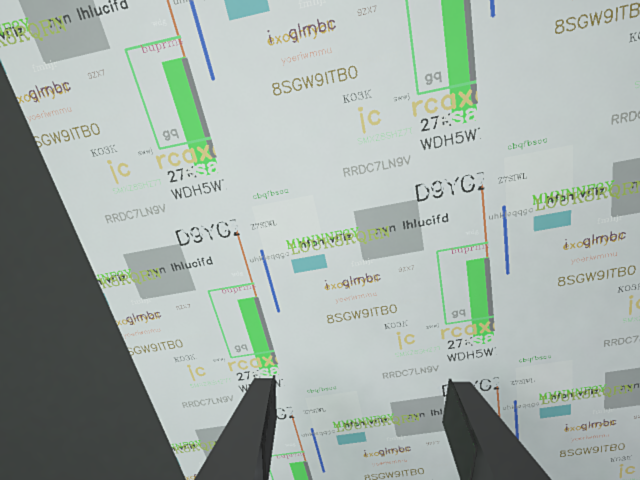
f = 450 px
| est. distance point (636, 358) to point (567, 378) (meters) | 0.02 |
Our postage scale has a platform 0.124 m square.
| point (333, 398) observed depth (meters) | 0.145 |
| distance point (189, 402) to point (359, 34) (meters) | 0.121 |
